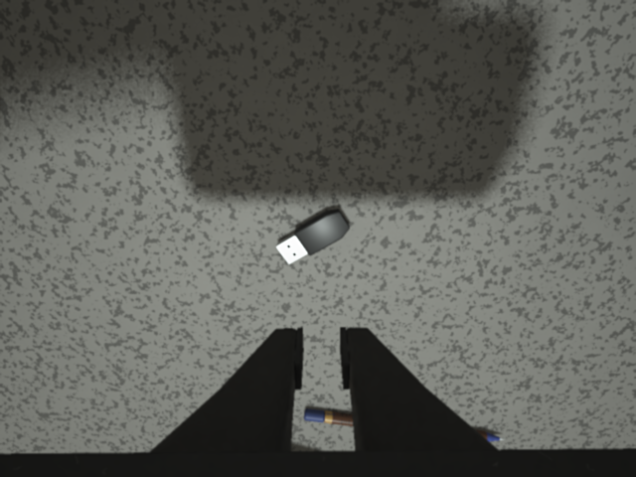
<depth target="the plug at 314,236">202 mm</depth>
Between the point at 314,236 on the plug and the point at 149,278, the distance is 109 mm.
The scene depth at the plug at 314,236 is 202 mm.
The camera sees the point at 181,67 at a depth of 176 mm.
